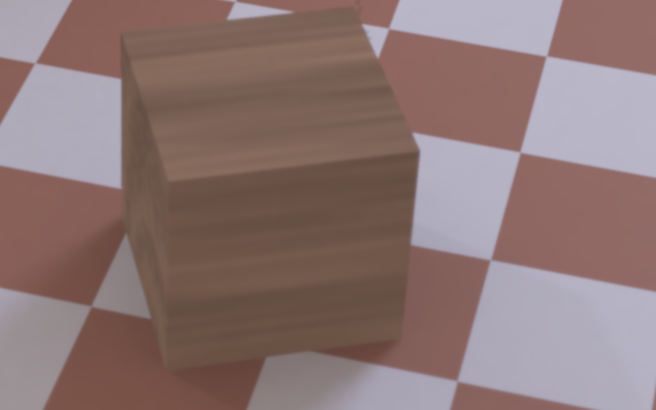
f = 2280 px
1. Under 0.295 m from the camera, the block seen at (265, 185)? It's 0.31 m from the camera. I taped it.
No.
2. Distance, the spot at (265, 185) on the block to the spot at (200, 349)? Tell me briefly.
I get 0.03 m.
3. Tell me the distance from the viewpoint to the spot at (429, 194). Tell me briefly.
0.362 m.
